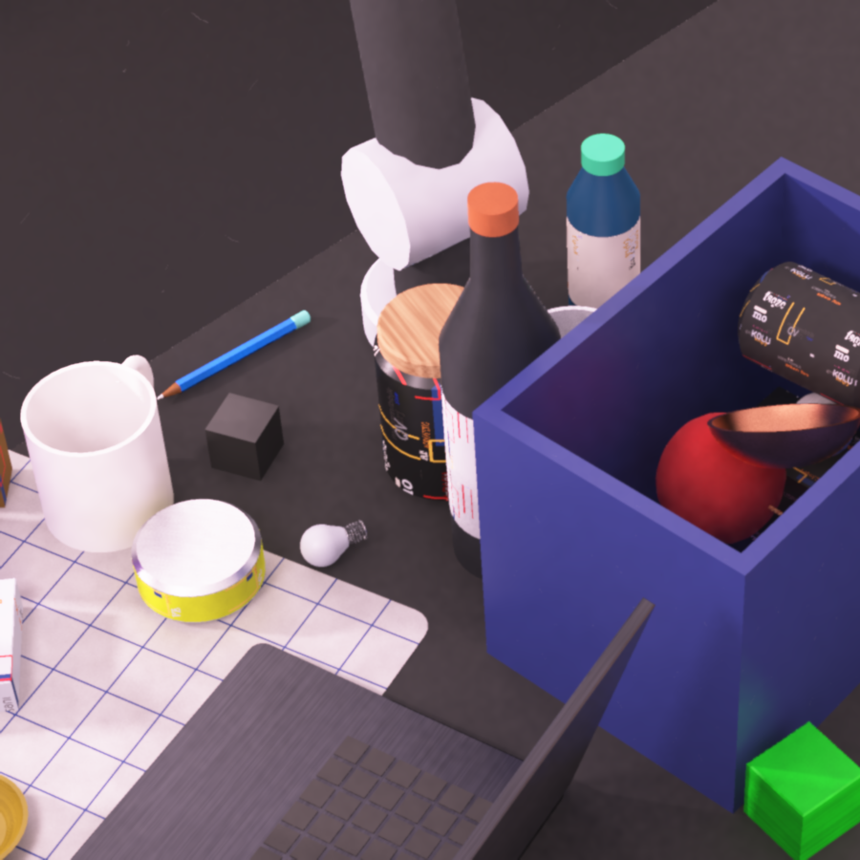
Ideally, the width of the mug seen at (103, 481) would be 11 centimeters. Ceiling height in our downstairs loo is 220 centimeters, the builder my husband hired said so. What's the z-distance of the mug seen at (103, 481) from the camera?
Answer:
167 centimeters
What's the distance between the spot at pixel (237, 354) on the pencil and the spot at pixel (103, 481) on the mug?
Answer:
20 centimeters
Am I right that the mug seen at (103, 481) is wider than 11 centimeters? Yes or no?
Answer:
no
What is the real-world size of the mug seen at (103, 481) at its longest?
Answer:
13 centimeters
